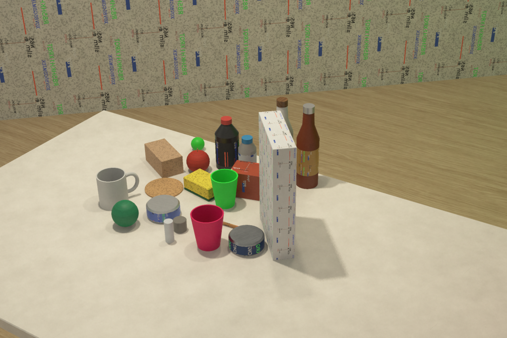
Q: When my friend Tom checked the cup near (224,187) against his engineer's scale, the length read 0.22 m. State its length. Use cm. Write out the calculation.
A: Physical size = 22.0 cm (from the question)
No estimate is needed, so the answer is 22.0 cm.
